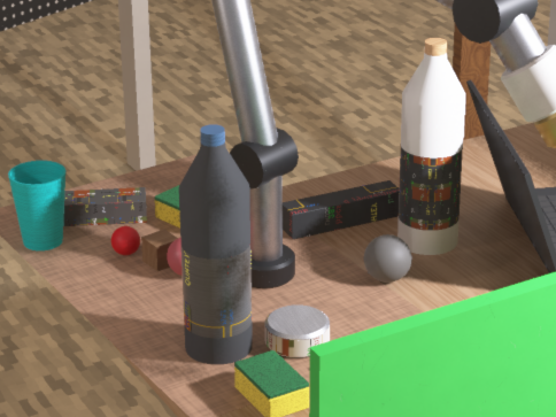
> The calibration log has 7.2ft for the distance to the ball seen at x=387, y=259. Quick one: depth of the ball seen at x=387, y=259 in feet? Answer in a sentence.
The camera sees the ball seen at x=387, y=259 at a depth of 7.2ft.
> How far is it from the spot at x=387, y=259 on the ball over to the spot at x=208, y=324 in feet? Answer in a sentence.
The segment joining the spot at x=387, y=259 on the ball and the spot at x=208, y=324 has a length of 1ft.
